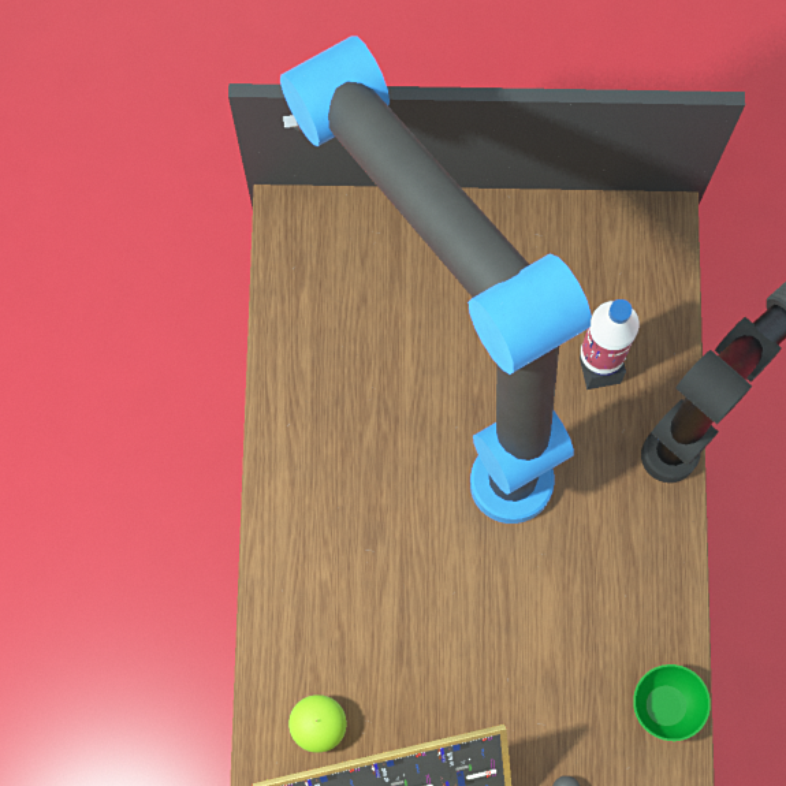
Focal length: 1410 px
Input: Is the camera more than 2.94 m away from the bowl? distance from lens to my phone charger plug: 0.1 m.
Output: No
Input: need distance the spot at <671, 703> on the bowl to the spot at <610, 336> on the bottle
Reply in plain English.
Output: Close to 0.52 m.
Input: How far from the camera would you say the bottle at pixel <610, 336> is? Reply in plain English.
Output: About 1.91 m from the camera.
